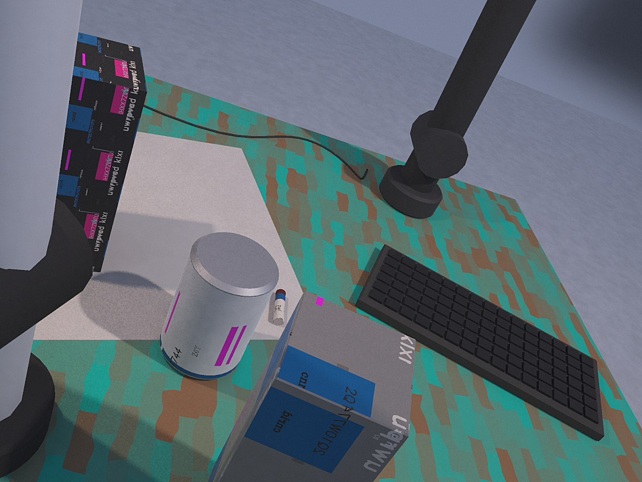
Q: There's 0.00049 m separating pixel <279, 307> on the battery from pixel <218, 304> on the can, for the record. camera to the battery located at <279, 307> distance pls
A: approximately 0.63 m
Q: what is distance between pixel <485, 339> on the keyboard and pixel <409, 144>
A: approximately 2.85 m
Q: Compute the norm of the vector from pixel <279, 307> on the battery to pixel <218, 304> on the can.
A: 0.00049 m can't be right. It looks like about 0.15 m.
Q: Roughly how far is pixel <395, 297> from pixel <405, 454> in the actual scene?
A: approximately 0.2 m
